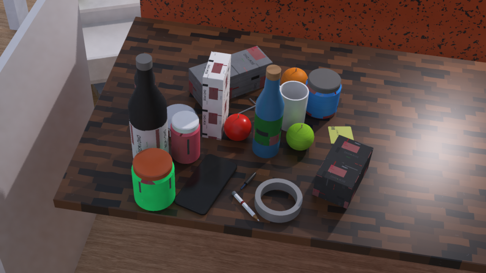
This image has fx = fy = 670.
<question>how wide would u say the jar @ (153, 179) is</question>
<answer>0.08 metres</answer>
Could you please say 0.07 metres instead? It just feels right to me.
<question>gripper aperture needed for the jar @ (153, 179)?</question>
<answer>0.08 metres</answer>
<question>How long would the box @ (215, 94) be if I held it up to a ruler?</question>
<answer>0.2 metres</answer>
